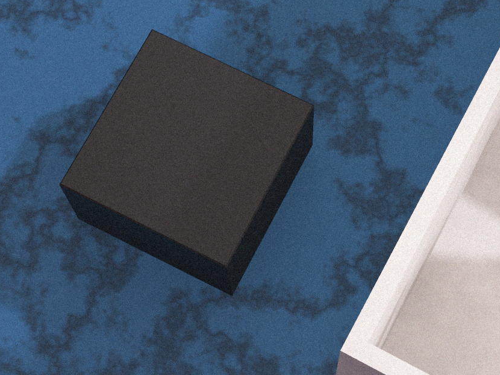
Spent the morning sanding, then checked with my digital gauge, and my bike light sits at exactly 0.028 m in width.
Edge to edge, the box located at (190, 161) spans 0.113 m.
